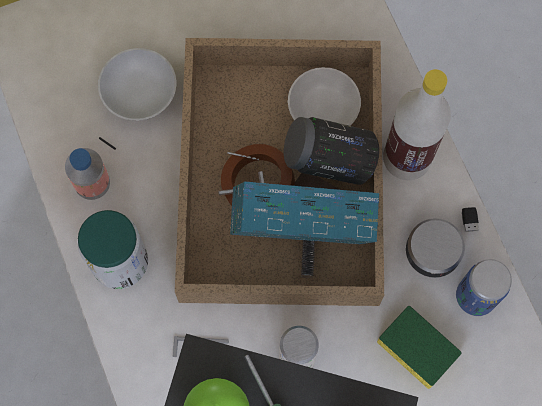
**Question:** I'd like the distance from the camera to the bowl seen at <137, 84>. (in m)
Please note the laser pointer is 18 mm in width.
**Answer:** Measured from the camera, the bowl seen at <137, 84> is 1.72 m away.

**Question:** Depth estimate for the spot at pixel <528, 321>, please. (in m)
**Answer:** The camera sees the spot at pixel <528, 321> at a depth of 1.61 m.

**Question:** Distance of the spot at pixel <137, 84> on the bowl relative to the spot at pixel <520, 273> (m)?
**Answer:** Measured in 3D, the distance from the spot at pixel <137, 84> on the bowl to the spot at pixel <520, 273> is 1 m.

